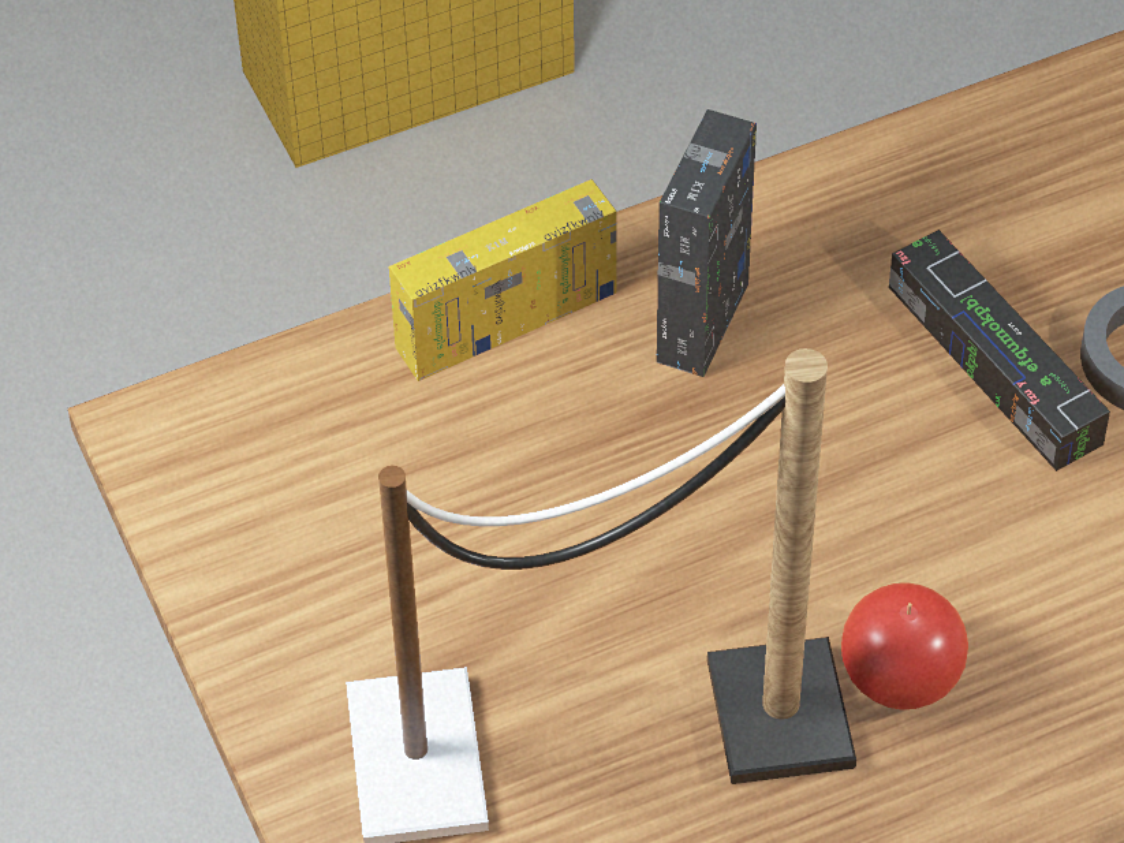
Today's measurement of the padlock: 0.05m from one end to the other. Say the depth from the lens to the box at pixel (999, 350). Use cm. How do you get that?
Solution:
Physical size ≈ 20.4 cm
Opposite edges: (906, 248), (1091, 450)
Apparent size = √((1091 - 906)² + (450 - 248)²) = 274 px
Focal length ≈ 3190 px
Distance = focal length × physical size / apparent size = 3190 × 20.4 / 274 = 237.5 cm
